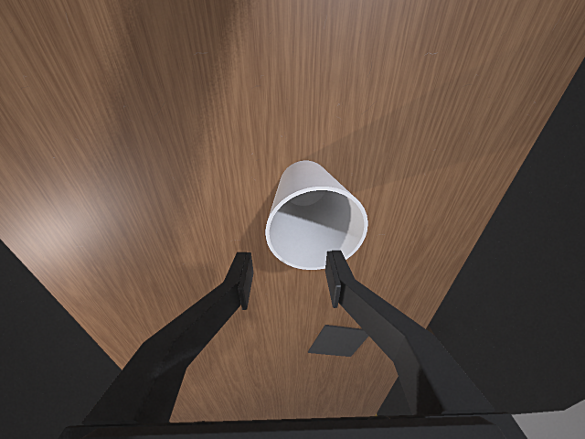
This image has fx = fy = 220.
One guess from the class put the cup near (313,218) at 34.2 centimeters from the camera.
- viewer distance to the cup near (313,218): 25.3 centimeters
